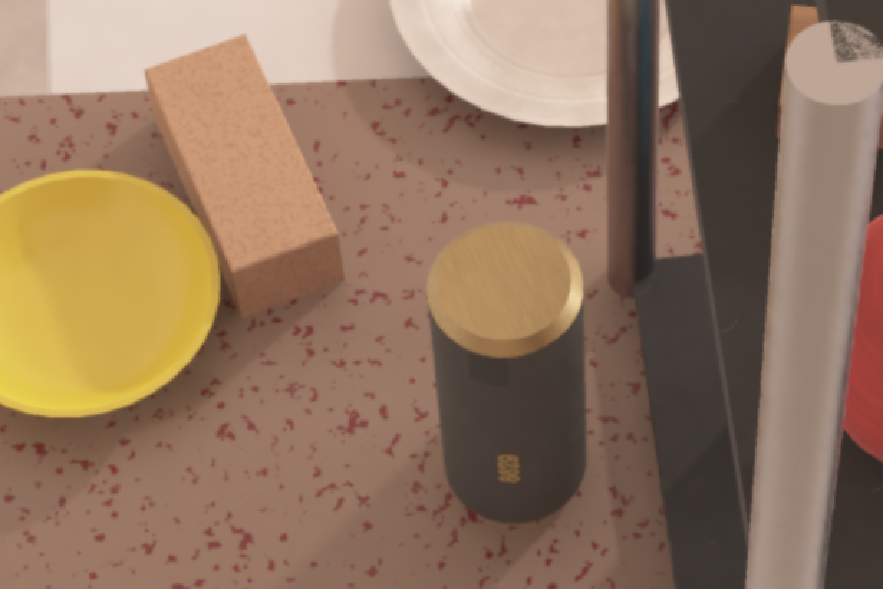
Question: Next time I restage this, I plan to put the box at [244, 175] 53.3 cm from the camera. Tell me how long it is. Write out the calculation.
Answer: Depth ≈ 126.3 cm
Opposite edges: (192, 53), (298, 296)
Span in the image = √((298 - 192)² + (296 - 53)²) = 265 px
Focal length ≈ 3280 px
Physical span = depth · span in the image / focal length = 126.3 · 265 / 3280 = 10.2 cm
